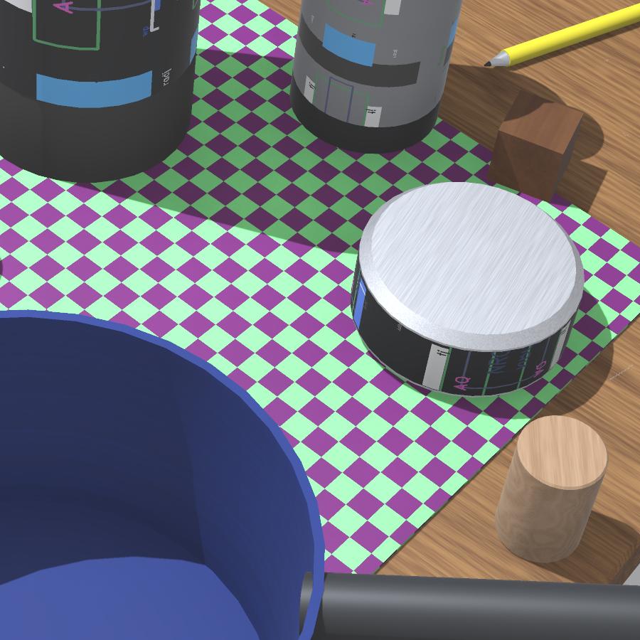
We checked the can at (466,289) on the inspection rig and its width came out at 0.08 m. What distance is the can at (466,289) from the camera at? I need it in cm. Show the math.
Physical size: about 8.0 cm (from the question)
Opposite edges: (355, 263), (575, 315)
Size in the image = sqrt((575 - 355)^2 + (315 - 263)^2) = 226 px
Focal length: about 1880 px
Depth = focal length * physical size / size in the image = 1880 * 8.0 / 226 = 66.5 cm
